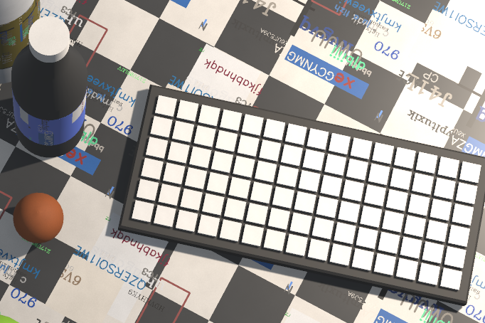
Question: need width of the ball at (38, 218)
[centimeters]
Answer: 4 cm

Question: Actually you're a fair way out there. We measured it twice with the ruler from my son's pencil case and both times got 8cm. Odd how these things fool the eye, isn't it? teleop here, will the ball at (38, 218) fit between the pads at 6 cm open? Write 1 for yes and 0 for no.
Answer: 0

